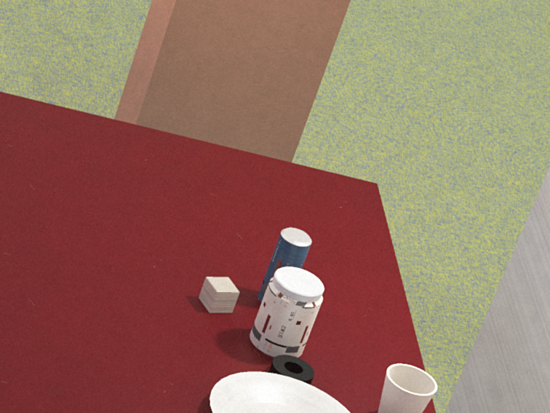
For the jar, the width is 0.09 metres.
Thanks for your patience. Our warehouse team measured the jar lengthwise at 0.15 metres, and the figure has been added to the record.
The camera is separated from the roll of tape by 3.73 metres.
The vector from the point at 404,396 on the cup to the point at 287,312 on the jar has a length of 0.23 metres.
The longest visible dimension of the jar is 0.15 metres.
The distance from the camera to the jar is 3.71 metres.
